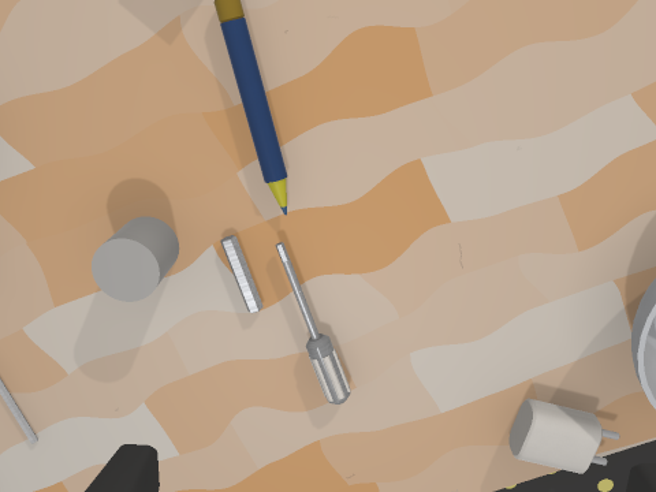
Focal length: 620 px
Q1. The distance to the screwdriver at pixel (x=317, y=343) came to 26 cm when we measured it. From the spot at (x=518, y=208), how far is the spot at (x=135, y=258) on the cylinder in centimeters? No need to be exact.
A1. It comes to 15 cm.

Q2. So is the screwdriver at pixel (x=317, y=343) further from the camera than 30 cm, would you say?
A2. No.

